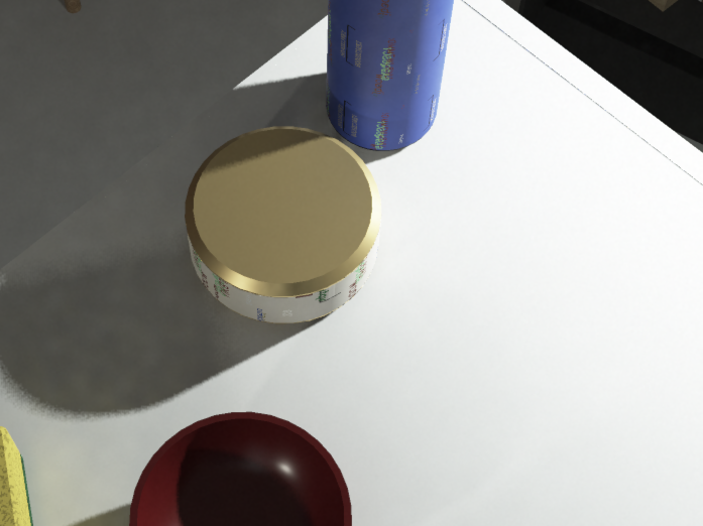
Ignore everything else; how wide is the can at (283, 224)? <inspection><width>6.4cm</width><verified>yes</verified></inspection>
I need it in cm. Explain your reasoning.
True span = 6.4 cm (as stated)
No estimate is needed, so the answer is 6.4 cm.
